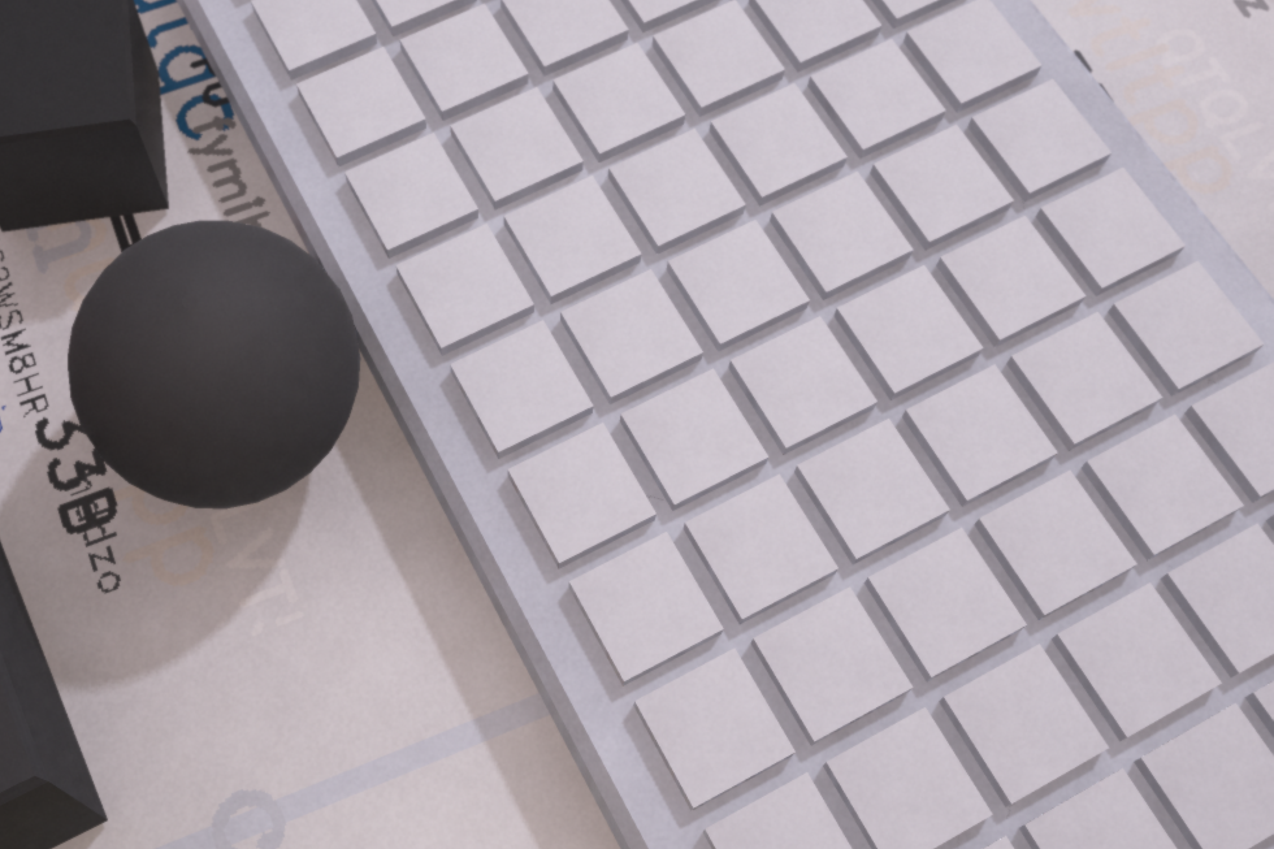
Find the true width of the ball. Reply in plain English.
The width of the ball is 4.1 centimetres.

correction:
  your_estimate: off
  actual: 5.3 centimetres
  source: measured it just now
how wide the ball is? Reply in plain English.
In reality, the ball is 5.3 centimetres wide.

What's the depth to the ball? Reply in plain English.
Relative to the camera, the ball sits at a depth of 28.4 centimetres.

